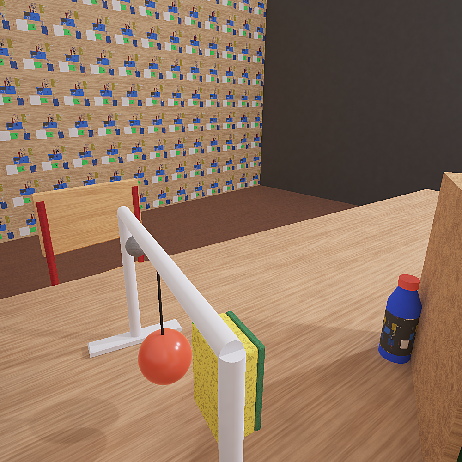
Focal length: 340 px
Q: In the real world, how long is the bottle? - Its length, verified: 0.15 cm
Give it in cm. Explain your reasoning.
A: 0.15 cm can't be right, so I'll go by the picture.
Distance from the camera ≈ 55.5 cm
Endpoints: (391, 361), (411, 275)
Apparent size = sqrt((411 - 391)^2 + (361 - 275)^2) = 88 px
Physical size = distance from the camera * apparent size / focal length = 55.5 * 88 / 340 = 14.4 cm
